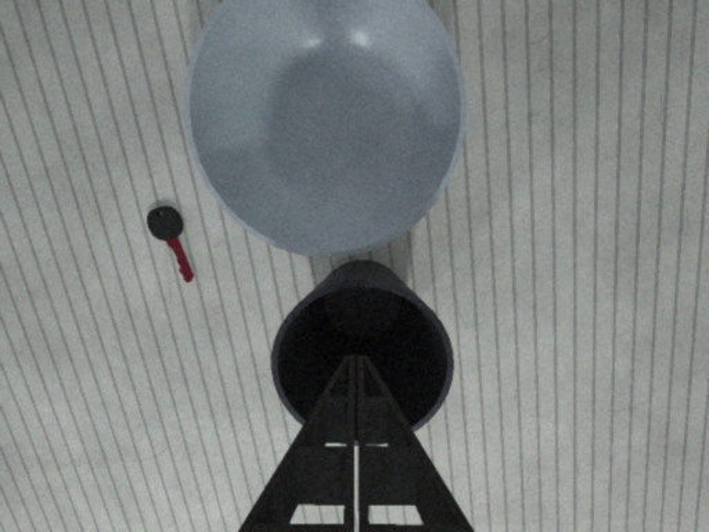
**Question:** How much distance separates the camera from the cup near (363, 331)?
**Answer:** 26.3 cm

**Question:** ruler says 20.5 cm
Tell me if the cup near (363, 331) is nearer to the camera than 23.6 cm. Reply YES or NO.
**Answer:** YES

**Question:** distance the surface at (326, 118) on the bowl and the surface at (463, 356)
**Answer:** 14.4 cm

